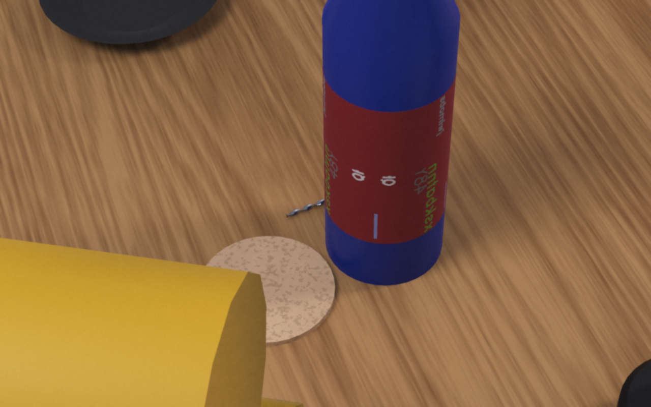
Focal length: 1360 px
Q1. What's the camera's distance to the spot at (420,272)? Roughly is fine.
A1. around 0.86 metres

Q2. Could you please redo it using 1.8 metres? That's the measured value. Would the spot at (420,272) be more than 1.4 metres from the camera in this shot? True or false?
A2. true

